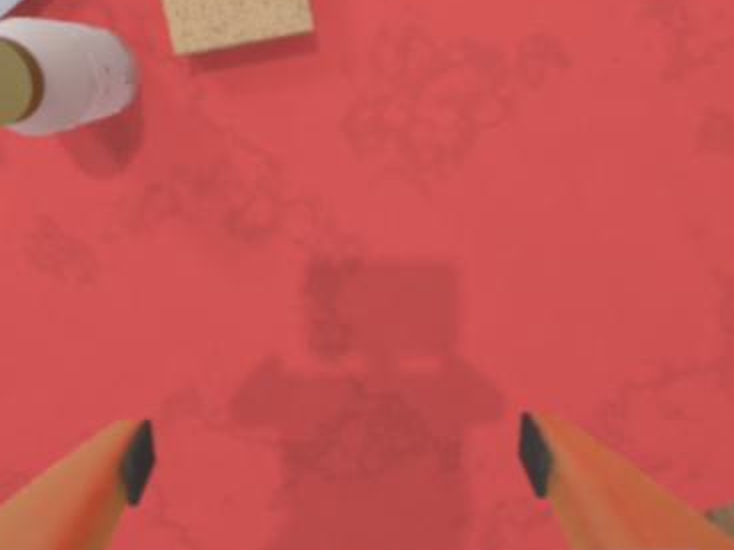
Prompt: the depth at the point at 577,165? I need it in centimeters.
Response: 39.9

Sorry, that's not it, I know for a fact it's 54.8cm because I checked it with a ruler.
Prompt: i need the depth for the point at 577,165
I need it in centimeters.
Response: 54.8

